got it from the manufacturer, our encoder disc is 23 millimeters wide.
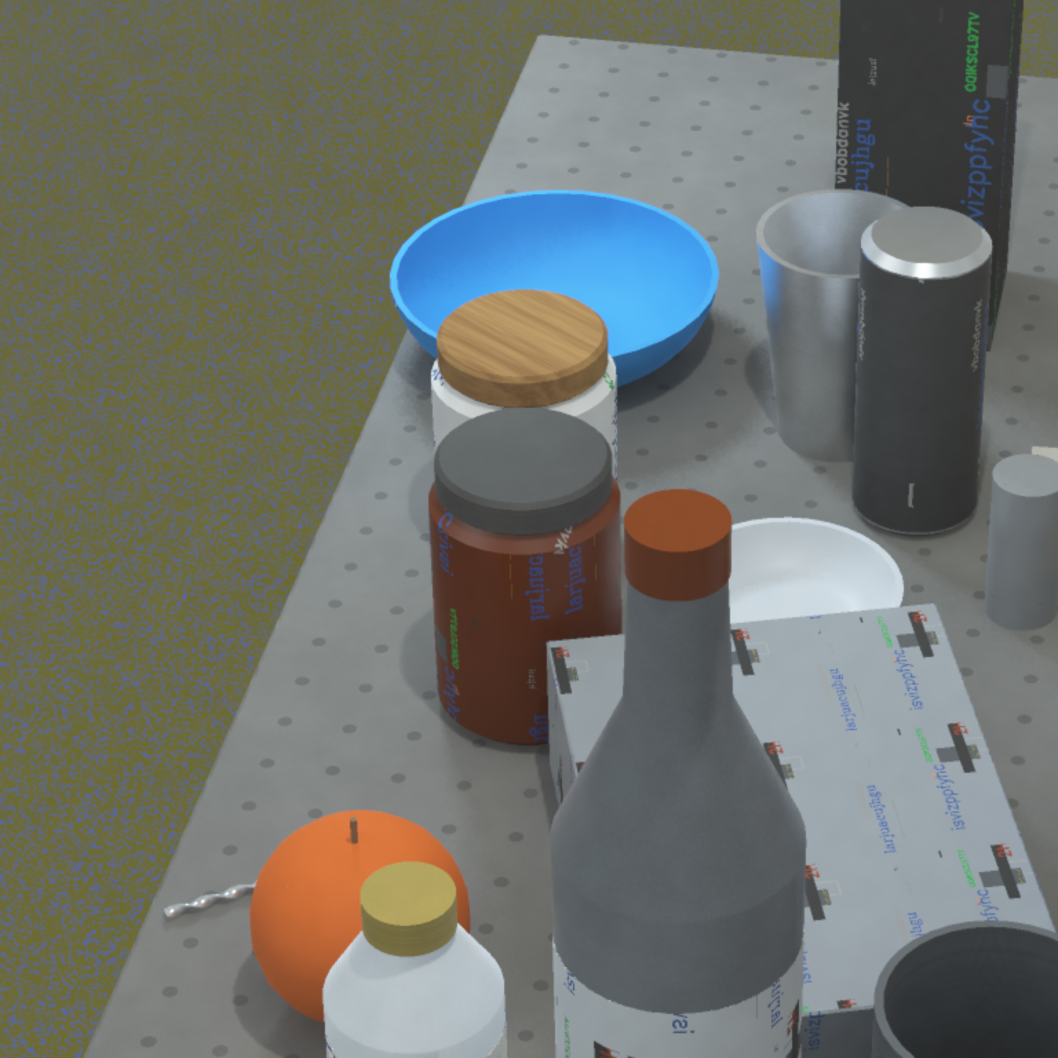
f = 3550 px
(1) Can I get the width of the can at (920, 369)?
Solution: ~52 millimeters
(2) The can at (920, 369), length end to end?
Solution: ~140 millimeters
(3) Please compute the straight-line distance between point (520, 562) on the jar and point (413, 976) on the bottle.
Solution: ~249 millimeters
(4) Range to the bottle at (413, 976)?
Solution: ~1107 millimeters
